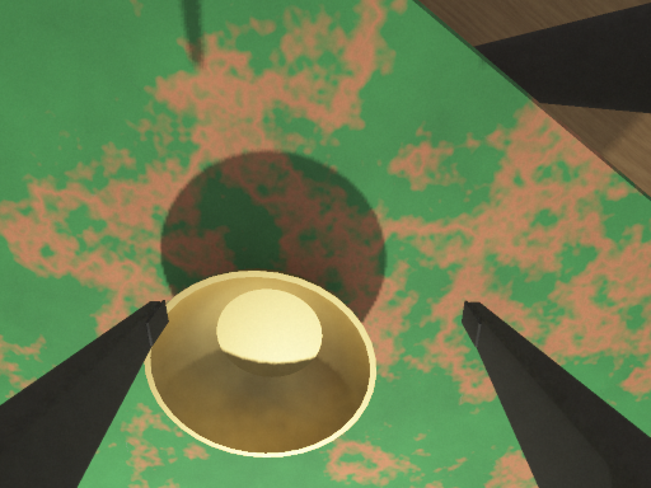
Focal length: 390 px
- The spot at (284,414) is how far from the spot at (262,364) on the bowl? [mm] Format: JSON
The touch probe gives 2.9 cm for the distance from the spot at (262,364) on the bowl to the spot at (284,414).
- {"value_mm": 29}
